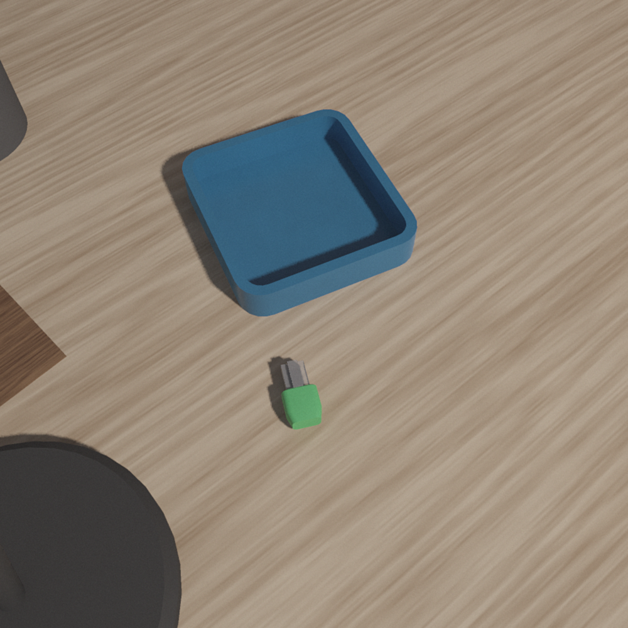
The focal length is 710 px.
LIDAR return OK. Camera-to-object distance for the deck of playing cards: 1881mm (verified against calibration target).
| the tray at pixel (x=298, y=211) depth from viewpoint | 417mm |
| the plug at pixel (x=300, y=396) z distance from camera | 346mm |
